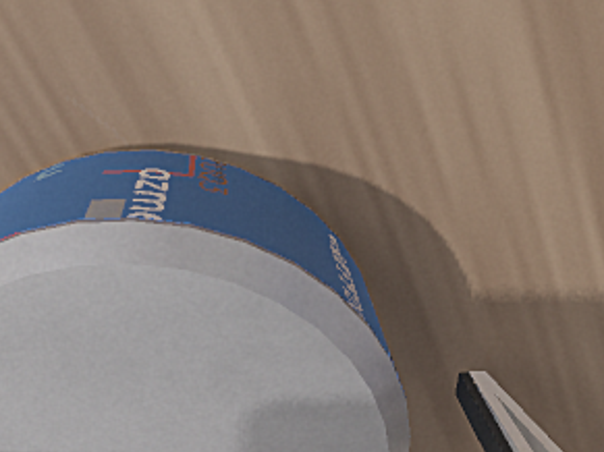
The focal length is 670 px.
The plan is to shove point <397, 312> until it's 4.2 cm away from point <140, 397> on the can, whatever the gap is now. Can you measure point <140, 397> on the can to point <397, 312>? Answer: Around 5.8 cm
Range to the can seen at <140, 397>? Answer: Around 9.2 cm
